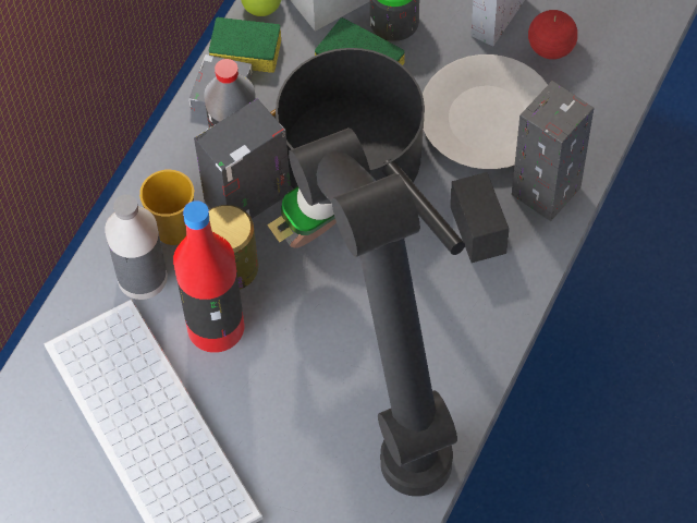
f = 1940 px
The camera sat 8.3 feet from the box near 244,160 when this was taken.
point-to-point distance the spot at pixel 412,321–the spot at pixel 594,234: 4.2 feet.
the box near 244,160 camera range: 8.3 feet.
